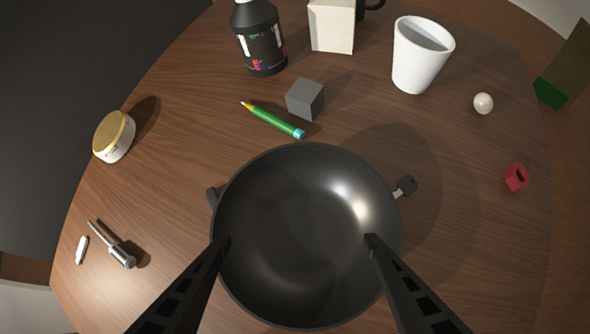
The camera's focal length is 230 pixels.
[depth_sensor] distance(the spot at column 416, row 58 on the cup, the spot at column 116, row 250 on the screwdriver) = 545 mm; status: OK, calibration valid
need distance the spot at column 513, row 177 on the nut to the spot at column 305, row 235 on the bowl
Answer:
It comes to 338 mm.
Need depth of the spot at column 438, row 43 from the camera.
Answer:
285 mm.
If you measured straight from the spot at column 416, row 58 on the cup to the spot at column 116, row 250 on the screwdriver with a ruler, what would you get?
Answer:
545 mm
